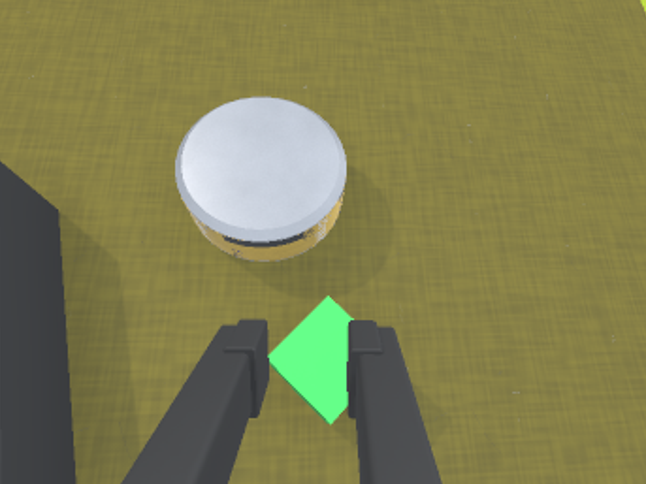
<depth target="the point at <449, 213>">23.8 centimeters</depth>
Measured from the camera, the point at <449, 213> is 23.8 centimeters away.
